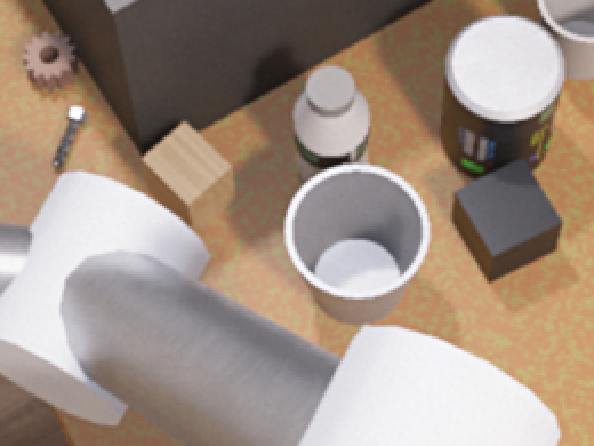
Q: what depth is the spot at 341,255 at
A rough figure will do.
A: 141 cm
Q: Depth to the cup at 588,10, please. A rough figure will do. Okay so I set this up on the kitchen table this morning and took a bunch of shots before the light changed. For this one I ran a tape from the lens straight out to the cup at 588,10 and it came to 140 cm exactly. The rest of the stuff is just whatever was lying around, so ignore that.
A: 140 cm
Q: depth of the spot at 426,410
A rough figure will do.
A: 91 cm
